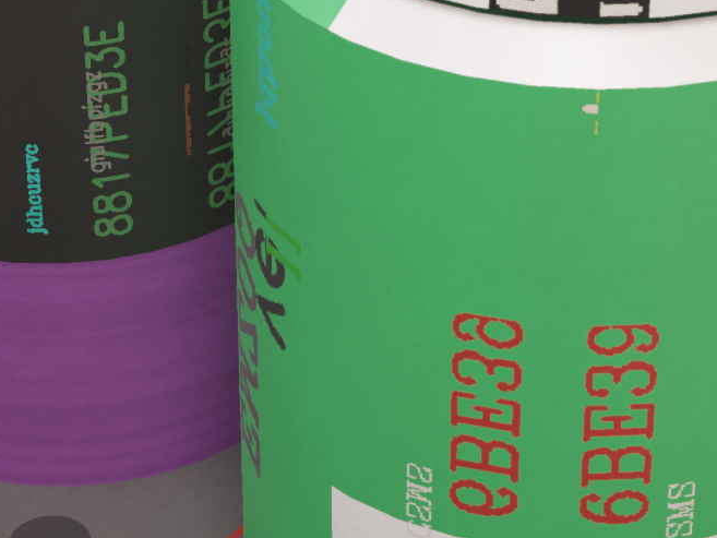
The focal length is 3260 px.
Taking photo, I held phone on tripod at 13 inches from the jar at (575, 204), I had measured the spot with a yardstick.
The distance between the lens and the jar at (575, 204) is 13 inches.
